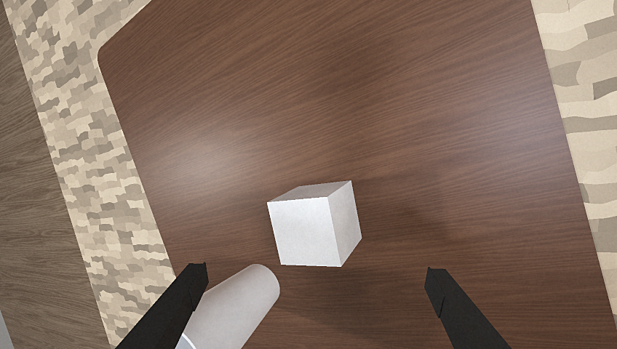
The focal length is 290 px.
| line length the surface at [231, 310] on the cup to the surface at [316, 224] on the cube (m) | 0.11 |
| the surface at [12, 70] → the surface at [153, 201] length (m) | 2.499 |
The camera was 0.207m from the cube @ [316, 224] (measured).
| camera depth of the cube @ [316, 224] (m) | 0.207 |
